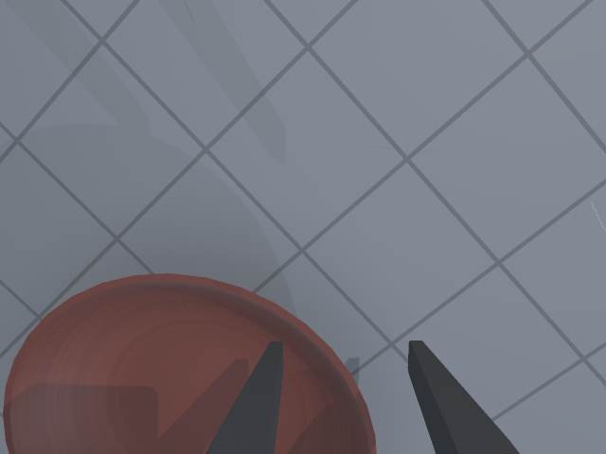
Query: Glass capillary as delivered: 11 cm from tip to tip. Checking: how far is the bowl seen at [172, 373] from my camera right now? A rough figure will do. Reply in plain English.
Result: The camera sees the bowl seen at [172, 373] at a depth of 22 cm.
